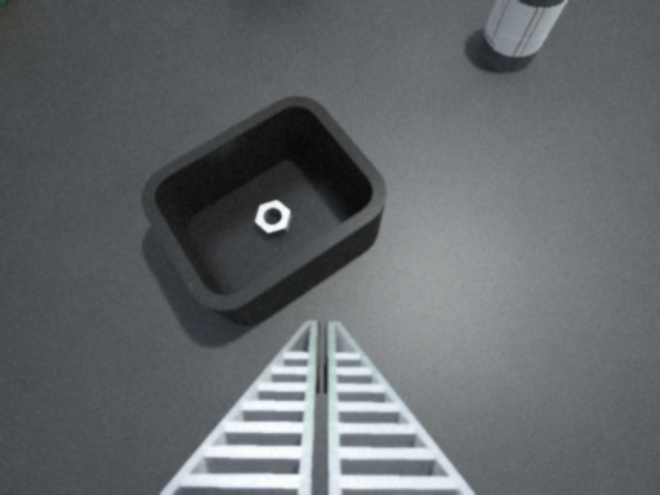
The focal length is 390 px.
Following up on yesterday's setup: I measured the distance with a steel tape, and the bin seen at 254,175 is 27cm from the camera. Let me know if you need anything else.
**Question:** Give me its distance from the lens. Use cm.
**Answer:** 27

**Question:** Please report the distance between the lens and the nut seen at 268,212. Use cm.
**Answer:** 25.8

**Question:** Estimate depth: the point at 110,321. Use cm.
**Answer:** 24.5

